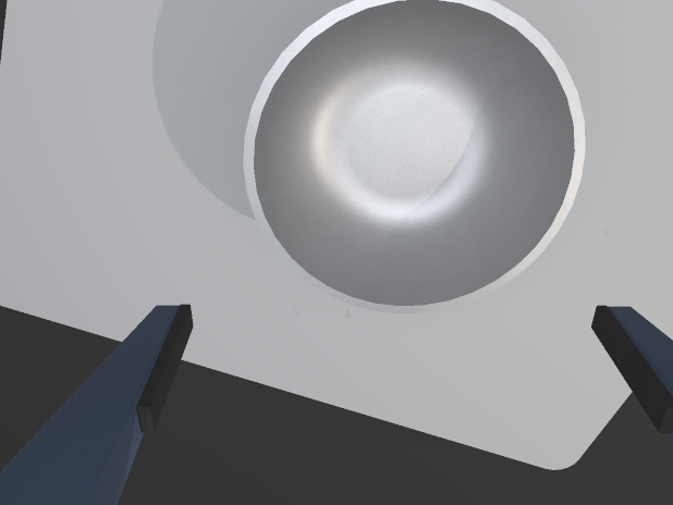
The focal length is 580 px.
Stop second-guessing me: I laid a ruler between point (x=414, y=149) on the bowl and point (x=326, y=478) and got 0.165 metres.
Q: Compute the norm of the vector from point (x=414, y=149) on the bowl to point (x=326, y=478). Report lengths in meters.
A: 0.165 metres
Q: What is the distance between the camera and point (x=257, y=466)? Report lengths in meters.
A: ~0.27 metres
